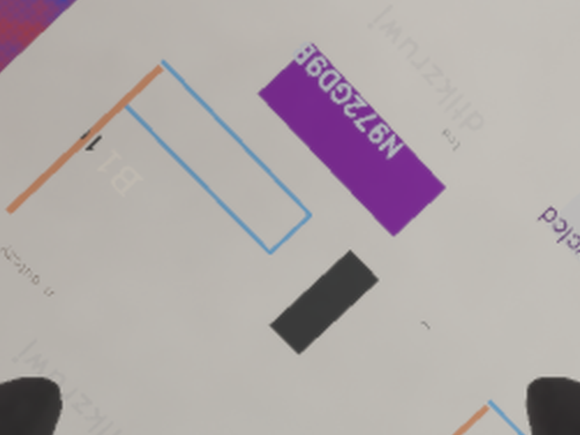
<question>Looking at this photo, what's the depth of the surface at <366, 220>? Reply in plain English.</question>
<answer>Looks like 0.166 metres.</answer>
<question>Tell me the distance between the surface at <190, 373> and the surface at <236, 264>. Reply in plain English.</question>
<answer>They're about 0.021 metres apart.</answer>
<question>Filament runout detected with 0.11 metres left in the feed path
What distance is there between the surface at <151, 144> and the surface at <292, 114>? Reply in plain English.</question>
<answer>I get 0.025 metres.</answer>
